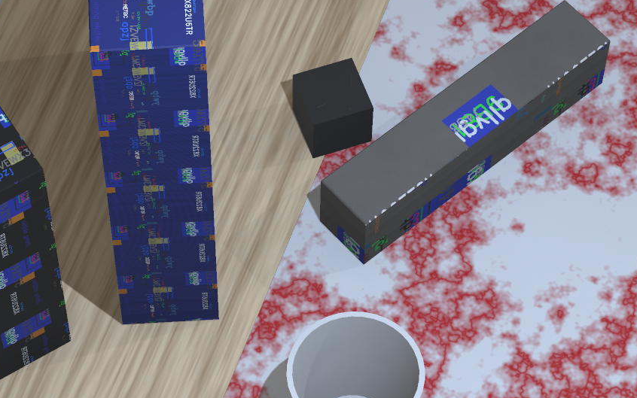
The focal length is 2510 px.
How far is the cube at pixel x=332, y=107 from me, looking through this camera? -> 1.44 metres
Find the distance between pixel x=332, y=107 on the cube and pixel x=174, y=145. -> 0.21 metres
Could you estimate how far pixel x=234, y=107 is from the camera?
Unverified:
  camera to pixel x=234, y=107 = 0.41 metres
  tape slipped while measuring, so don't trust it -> 1.48 metres
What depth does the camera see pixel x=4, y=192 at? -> 1.24 metres
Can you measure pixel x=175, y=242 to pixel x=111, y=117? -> 0.13 metres
